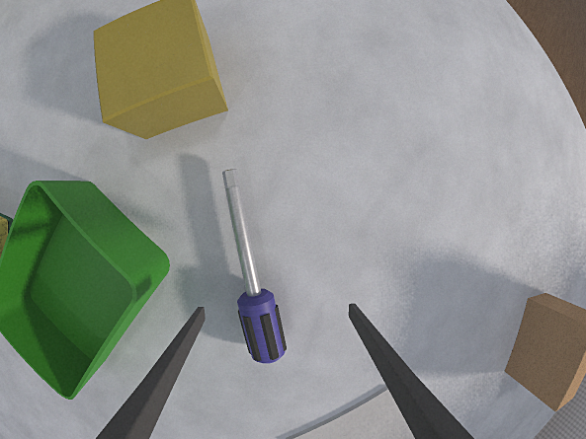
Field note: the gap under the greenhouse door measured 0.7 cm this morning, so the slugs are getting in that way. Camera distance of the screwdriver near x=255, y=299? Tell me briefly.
In camera coordinates, the screwdriver near x=255, y=299 has a depth of 15.2 cm.
